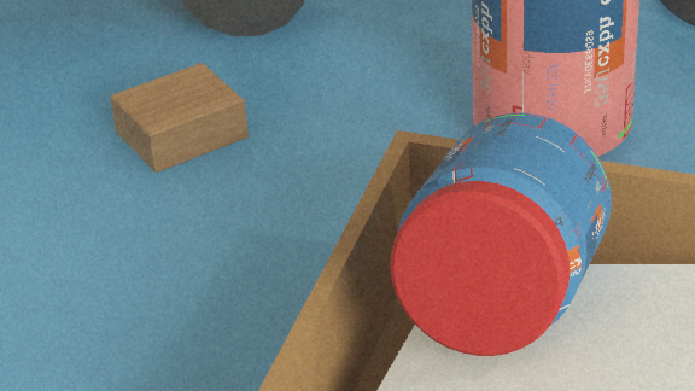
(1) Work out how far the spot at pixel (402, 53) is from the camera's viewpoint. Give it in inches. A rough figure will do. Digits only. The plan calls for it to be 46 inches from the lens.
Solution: 39
